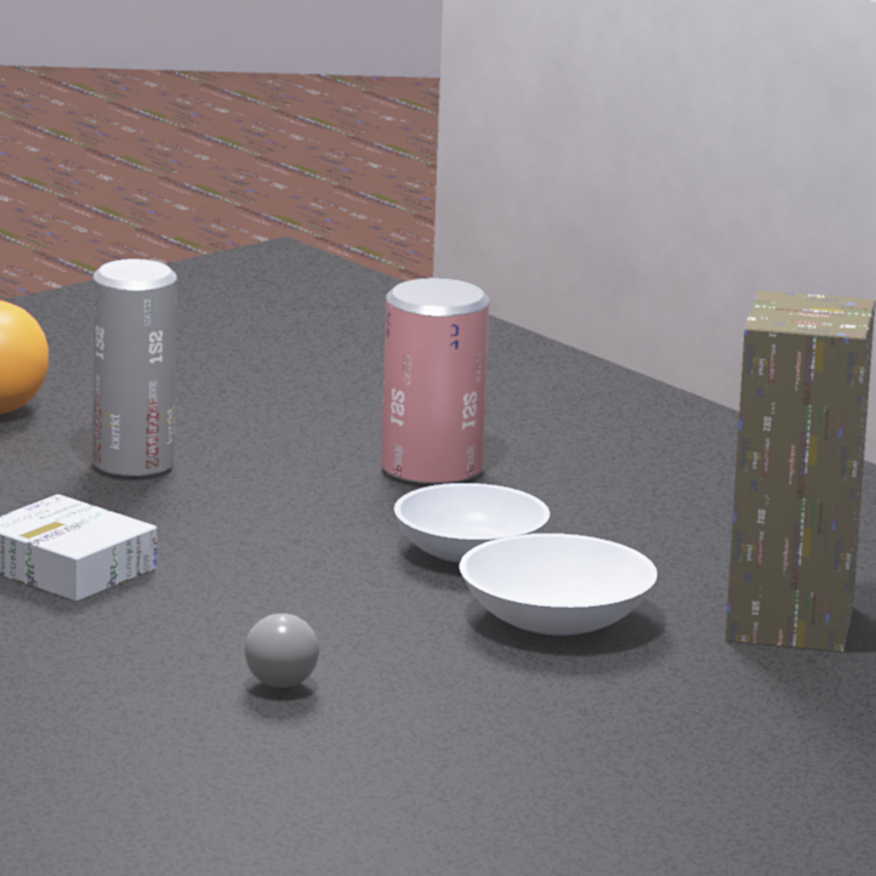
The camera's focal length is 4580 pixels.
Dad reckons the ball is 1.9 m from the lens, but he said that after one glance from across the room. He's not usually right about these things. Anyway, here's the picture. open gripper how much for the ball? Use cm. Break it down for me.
Depth ~ 262.2 cm
Endpoints: (245, 650), (318, 650)
Size in the image = 318 - 245 = 73 px
Physical size = depth * size in the image / focal length = 262.2 * 73 / 4580 = 4.2 cm
